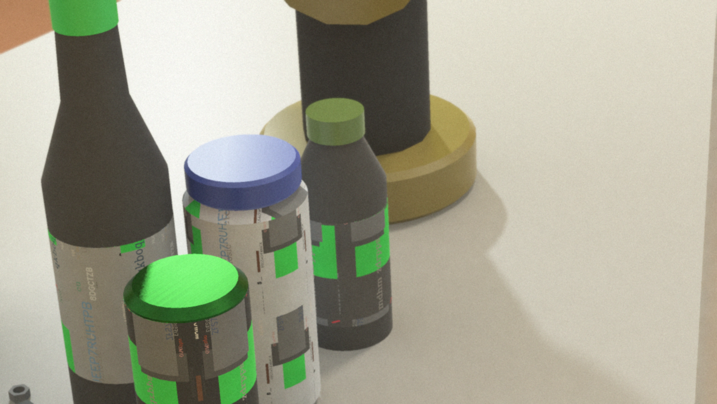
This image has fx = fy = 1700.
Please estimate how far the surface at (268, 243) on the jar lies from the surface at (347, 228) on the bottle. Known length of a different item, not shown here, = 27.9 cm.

8.6 cm

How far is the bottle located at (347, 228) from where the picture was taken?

87.5 cm

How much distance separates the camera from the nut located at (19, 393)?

87.8 cm

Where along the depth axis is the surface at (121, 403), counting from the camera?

82.4 cm

